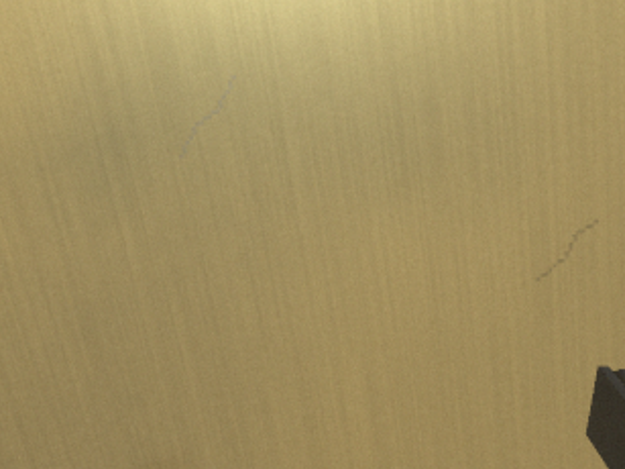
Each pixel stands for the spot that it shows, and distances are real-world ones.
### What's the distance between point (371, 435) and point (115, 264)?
2.1 in

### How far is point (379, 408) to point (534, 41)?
2.6 in

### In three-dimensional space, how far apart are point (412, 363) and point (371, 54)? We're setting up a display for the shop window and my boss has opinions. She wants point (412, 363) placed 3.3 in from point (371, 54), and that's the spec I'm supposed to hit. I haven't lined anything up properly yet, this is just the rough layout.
2.1 in

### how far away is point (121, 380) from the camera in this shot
5.6 in

